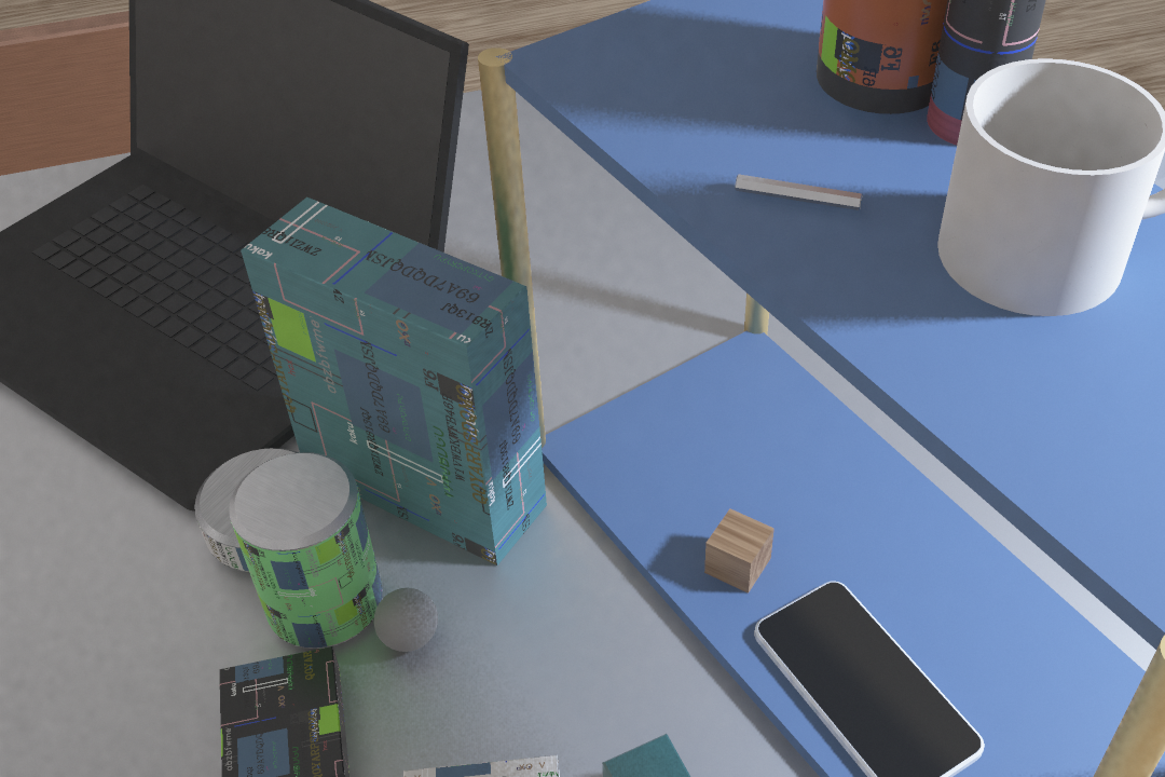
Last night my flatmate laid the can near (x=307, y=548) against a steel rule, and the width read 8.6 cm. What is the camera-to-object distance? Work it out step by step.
True size ≈ 8.6 cm (given)
Endpoints: (249, 572), (367, 528)
Apparent size = sqrt((367 - 249)^2 + (572 - 528)^2) = 126 px
Focal length ≈ 1320 px
Distance = focal length * true size / apparent size = 1320 * 8.6 / 126 = 90.1 cm
